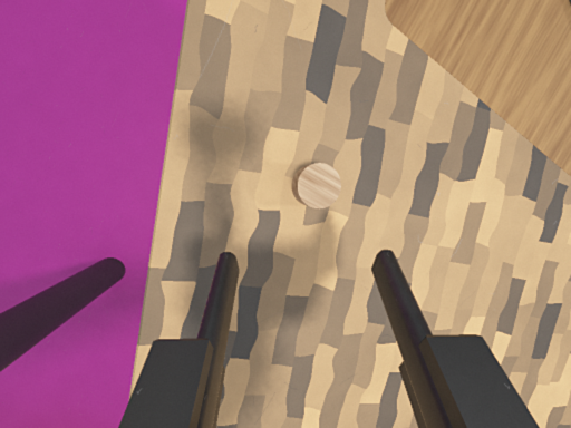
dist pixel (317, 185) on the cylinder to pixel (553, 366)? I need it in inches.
15
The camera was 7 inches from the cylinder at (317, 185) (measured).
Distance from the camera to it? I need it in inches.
7
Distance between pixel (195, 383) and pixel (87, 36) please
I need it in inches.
41
